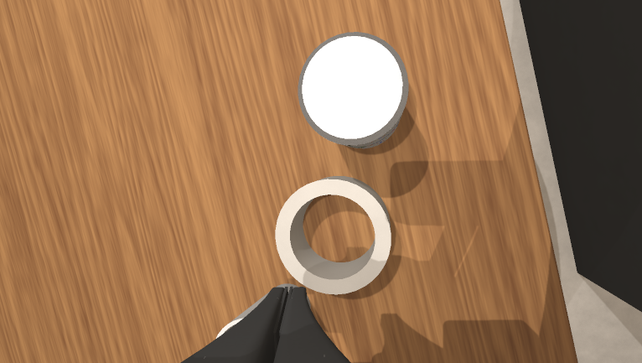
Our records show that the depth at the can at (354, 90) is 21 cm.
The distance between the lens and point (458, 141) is 30 cm.
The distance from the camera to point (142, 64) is 36 cm.
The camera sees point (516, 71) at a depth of 88 cm.
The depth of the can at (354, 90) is 21 cm.
